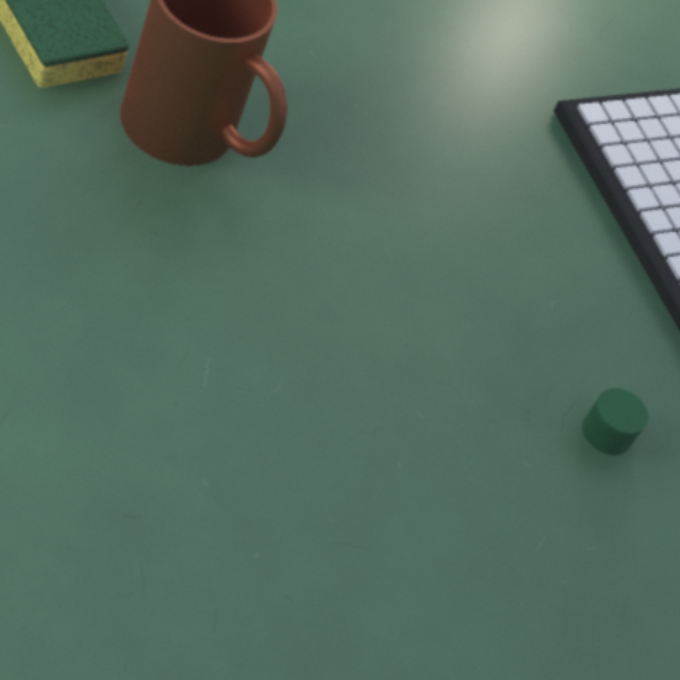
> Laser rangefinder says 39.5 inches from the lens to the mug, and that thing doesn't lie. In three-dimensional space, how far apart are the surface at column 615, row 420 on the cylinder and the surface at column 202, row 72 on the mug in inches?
about 11.7 inches
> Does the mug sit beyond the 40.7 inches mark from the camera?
nope
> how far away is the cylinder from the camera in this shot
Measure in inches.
about 39.5 inches
